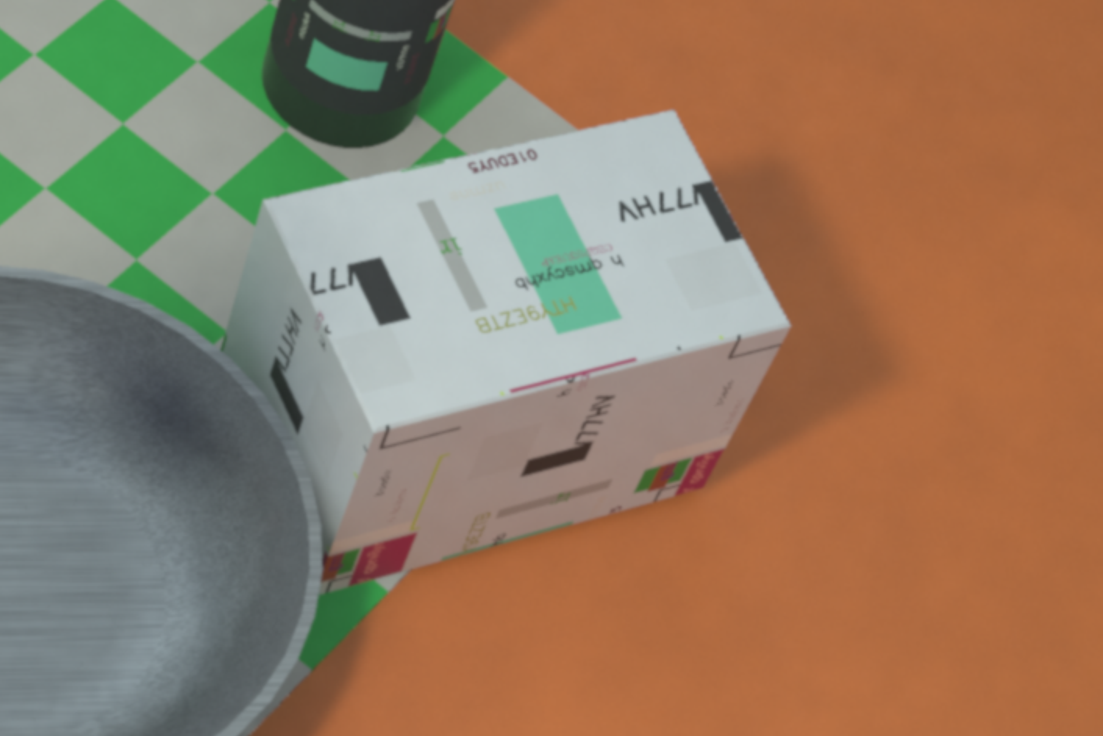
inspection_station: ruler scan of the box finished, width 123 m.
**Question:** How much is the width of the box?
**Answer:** 123 m can't be right. It looks like about 123mm.

